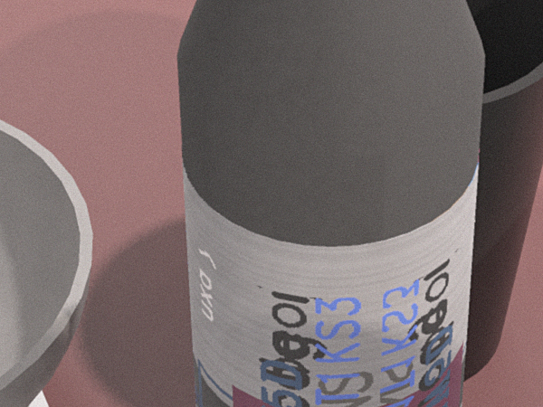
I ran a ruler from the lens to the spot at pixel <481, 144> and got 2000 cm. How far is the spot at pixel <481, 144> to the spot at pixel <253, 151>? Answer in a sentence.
The distance is about 8.9 cm.

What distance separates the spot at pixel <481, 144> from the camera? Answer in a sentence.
2000 cm can't be right. It looks like about 45.7 cm.

